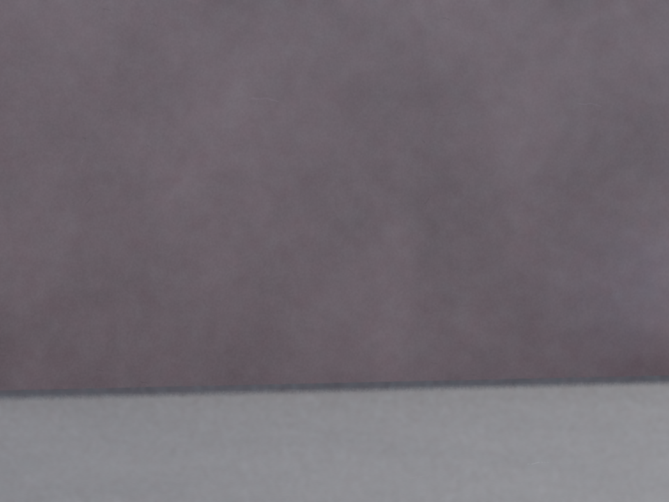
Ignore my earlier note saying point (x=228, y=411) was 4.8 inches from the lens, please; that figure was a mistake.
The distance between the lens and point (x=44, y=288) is 30.3 inches.
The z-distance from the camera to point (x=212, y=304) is 31.1 inches.
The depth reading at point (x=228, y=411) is 29.3 inches.
